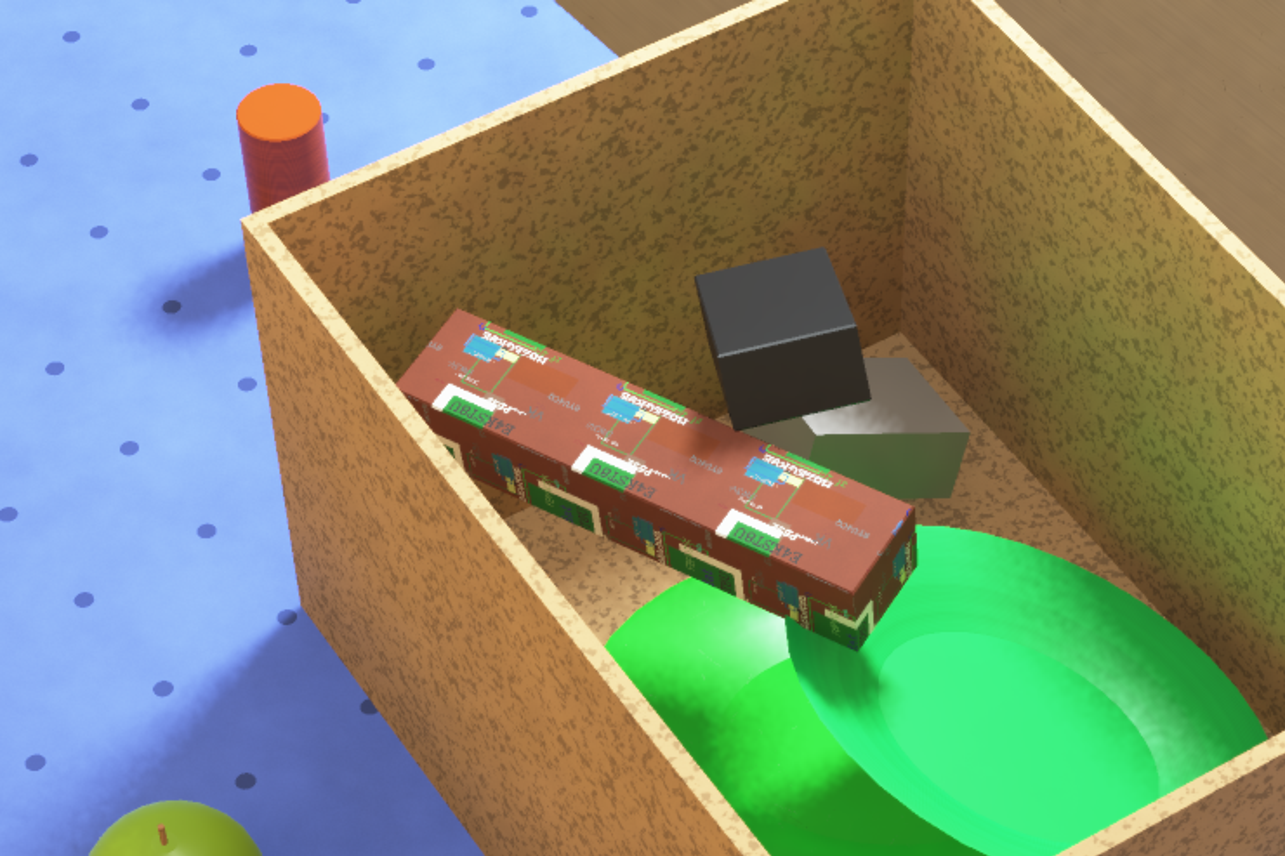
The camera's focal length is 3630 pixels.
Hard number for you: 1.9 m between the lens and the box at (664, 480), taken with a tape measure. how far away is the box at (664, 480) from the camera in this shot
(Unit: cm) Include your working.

Distance from the camera ≈ 190.0 cm (as stated)
There's nothing to calculate: the depth is 190.0 cm.
